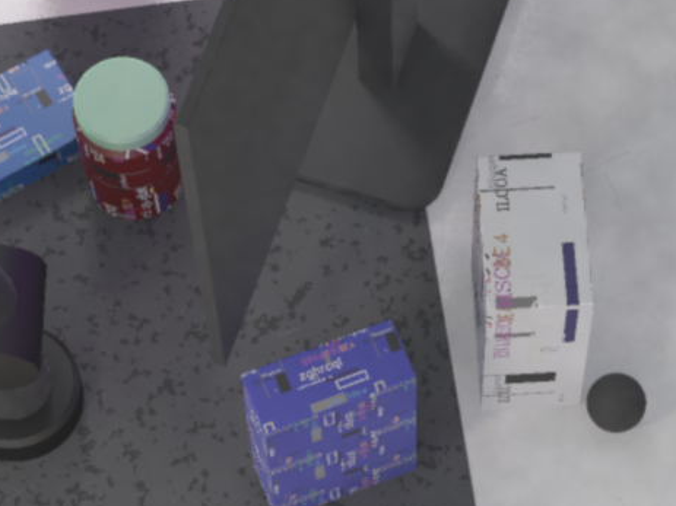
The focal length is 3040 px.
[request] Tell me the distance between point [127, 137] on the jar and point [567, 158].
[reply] around 29 centimetres
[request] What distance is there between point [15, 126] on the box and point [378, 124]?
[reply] around 25 centimetres
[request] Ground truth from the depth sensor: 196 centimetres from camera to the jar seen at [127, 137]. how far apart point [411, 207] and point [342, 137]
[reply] around 7 centimetres
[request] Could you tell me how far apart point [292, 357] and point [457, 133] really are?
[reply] around 30 centimetres
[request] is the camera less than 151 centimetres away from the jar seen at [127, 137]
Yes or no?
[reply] no
